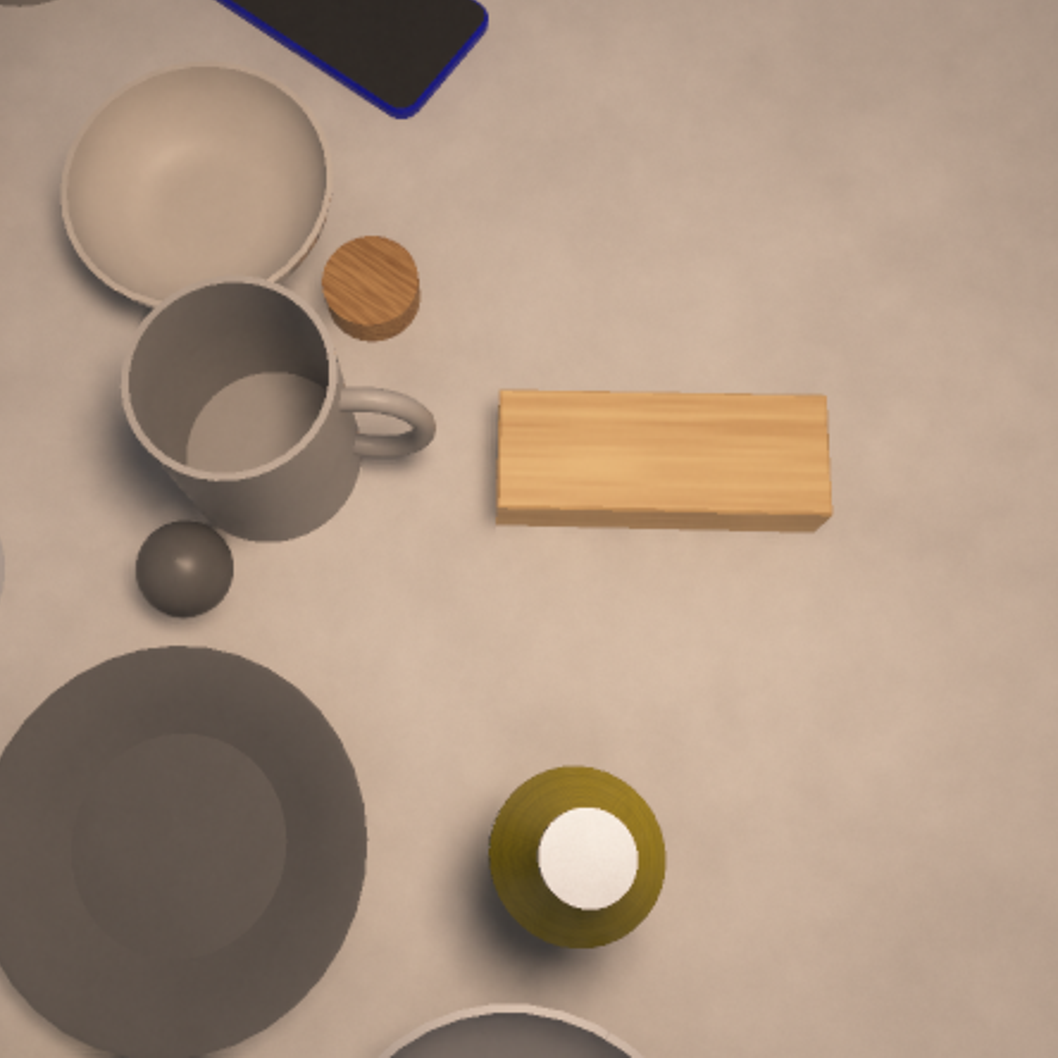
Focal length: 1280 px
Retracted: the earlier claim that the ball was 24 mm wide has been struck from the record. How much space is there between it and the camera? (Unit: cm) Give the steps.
Physical size ≈ 4.0 cm
Endpoints: (137, 568), (232, 568)
Apparent size = 232 − 137 = 95 px
Depth = focal length × physical size ÷ apparent size = 1280 × 4.0 ÷ 95 = 53.9 cm
